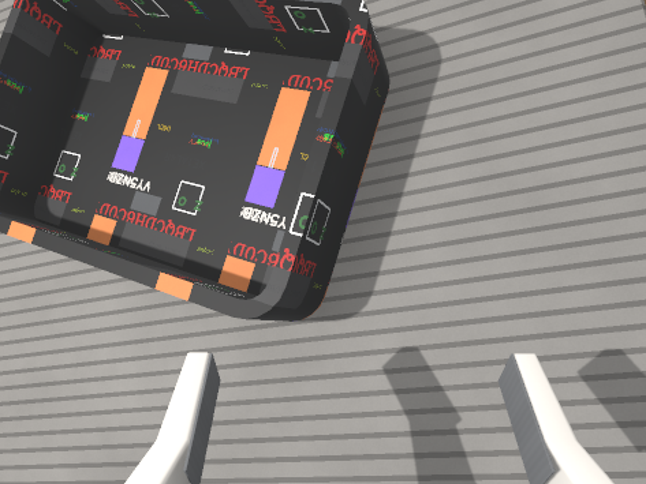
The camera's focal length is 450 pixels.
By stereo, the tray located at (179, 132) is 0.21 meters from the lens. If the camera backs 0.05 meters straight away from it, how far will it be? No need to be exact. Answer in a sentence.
It works out to 0.26 meters.
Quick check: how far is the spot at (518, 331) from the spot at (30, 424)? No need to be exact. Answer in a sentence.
I get 0.22 meters.
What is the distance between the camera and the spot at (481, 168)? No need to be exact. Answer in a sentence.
That's 0.17 meters.
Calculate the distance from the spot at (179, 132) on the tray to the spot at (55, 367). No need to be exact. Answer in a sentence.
I get 0.12 meters.
